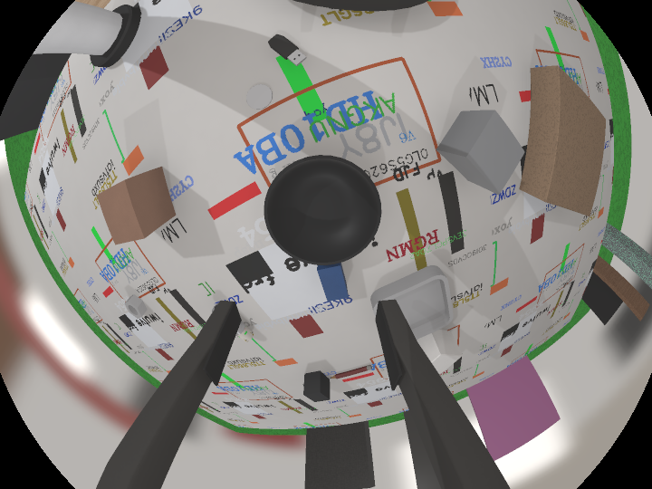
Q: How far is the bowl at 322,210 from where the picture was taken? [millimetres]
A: 211
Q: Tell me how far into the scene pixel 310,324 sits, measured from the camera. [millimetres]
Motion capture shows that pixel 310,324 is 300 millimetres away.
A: 300
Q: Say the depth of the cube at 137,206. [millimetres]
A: 152
